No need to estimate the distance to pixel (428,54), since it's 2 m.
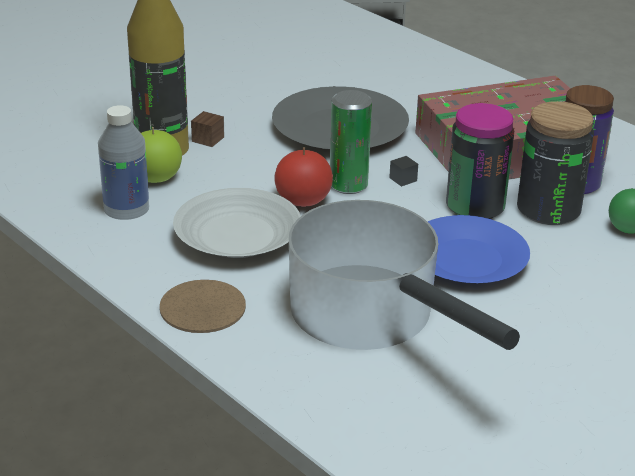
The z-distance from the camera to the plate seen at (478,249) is 1.5 m.
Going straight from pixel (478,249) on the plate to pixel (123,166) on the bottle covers 0.5 m.
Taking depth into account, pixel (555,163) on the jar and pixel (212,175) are 0.5 m apart.
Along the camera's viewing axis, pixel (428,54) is 2 m out.
